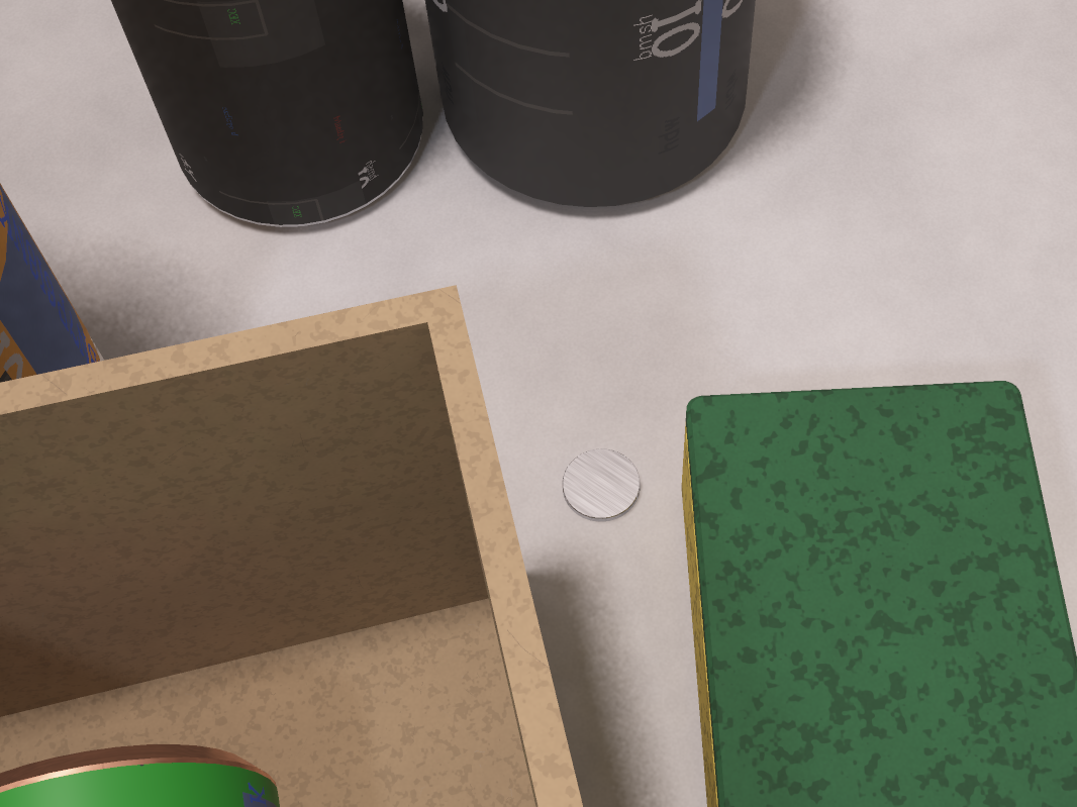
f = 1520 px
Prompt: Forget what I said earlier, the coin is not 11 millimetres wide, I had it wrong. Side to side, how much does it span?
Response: 18 millimetres

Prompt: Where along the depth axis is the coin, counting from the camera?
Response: 358 millimetres

